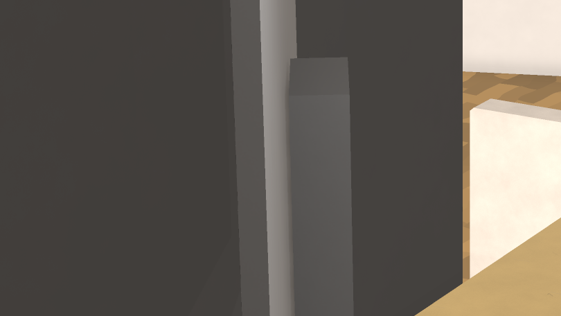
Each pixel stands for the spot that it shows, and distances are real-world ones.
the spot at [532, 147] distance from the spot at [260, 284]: 232.1 cm
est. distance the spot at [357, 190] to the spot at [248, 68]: 91.9 cm
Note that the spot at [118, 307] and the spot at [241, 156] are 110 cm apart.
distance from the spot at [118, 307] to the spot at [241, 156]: 110 cm
